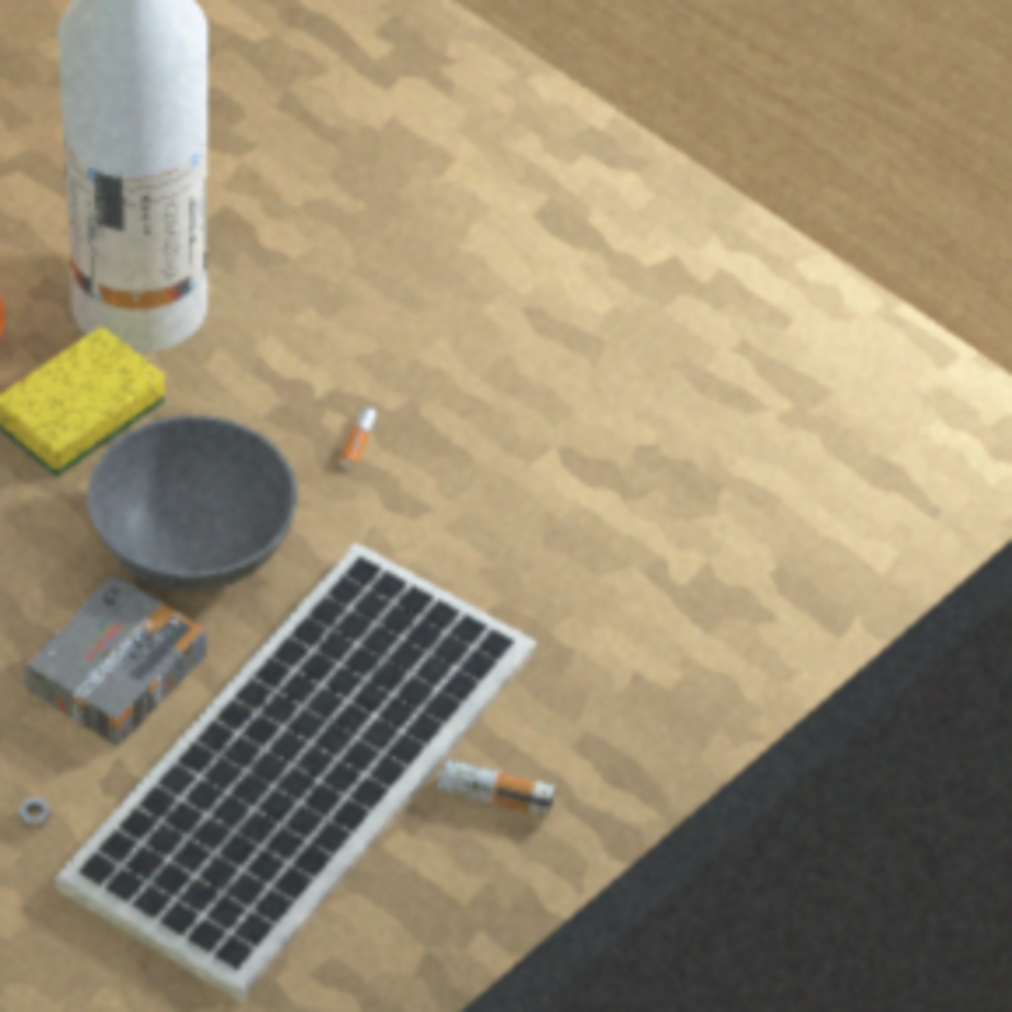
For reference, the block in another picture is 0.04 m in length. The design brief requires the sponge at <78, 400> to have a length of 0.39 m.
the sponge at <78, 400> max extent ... 0.1 m
